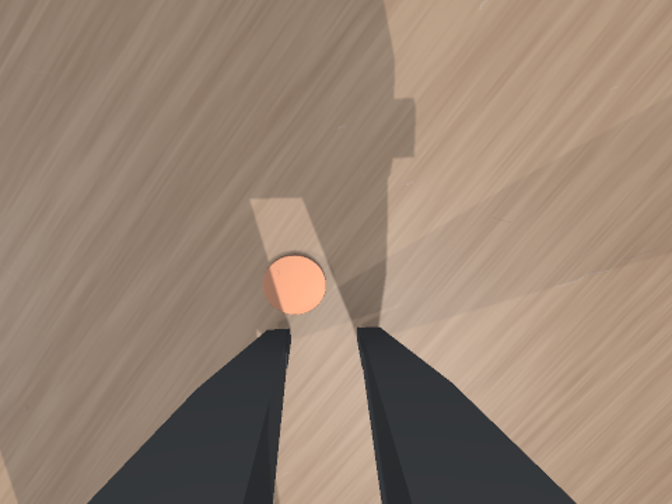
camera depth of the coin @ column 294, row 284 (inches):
6.8
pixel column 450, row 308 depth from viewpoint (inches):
7
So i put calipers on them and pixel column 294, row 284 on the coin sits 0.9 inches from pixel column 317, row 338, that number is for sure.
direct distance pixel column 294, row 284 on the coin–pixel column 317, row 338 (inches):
0.9
